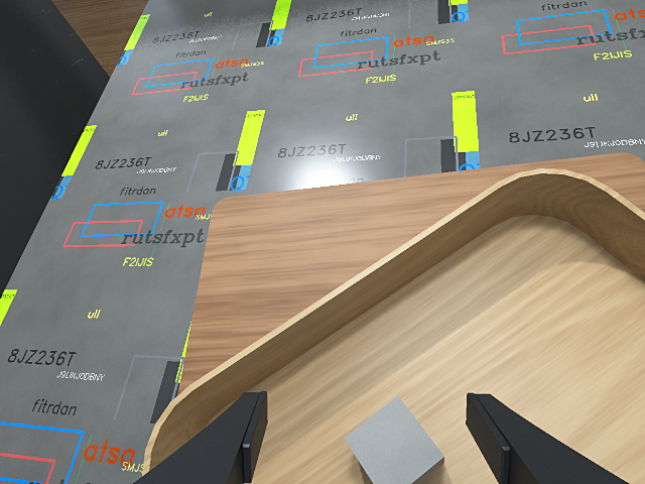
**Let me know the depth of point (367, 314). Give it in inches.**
About 10.5 inches

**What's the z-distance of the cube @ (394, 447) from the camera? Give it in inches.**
About 7.8 inches

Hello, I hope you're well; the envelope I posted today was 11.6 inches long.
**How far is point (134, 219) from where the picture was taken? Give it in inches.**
About 13.9 inches

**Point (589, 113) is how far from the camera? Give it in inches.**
About 12.2 inches

